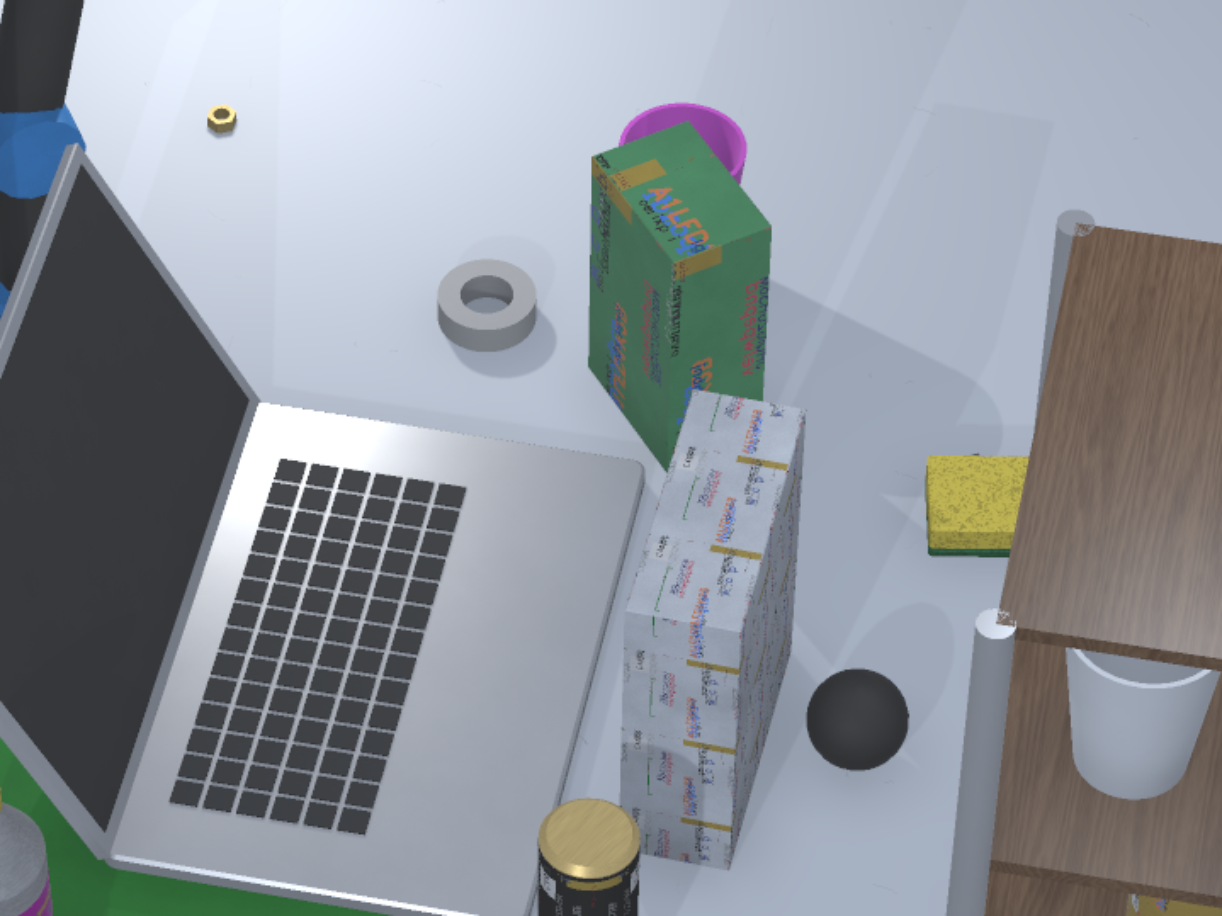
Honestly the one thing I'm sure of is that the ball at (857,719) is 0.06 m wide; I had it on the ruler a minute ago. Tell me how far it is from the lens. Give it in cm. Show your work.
Actual size = 6.0 cm (as stated)
Edge pixels: (821, 684), (893, 756)
Apparent size = √((893 − 821)² + (756 − 684)²) = 102 px
Focal length ≈ 5390 px
Distance from the camera = focal length × actual size ÷ apparent size = 5390 × 6.0 ÷ 102 = 317.1 cm
